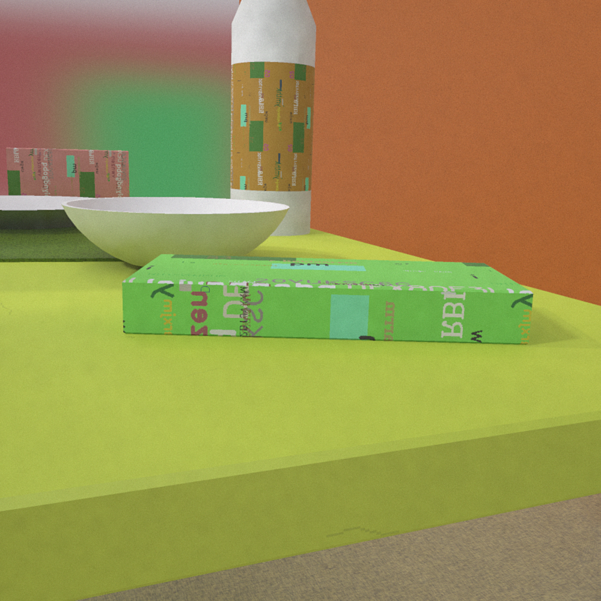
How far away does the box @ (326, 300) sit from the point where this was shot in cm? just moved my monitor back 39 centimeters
28 centimeters
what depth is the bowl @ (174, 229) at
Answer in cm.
39 centimeters
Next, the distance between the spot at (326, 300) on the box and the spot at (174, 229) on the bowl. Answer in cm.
14 centimeters
